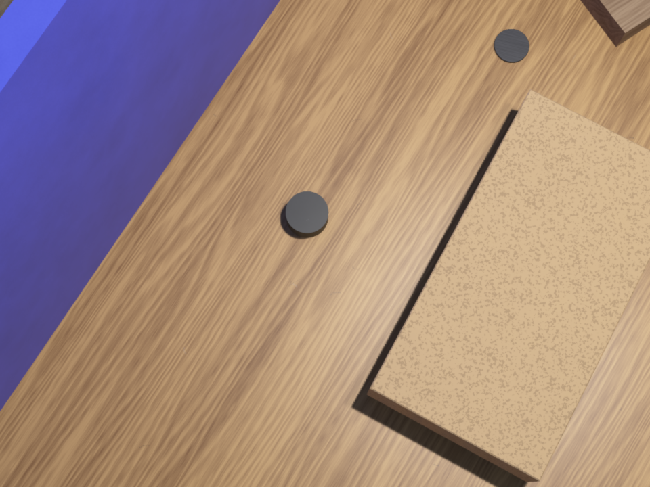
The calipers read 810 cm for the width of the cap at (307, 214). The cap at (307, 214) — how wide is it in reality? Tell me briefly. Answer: It looks closer to 2.9 cm, so I'd double-check that 810 cm.
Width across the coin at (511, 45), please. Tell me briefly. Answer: 2.5 cm wide.
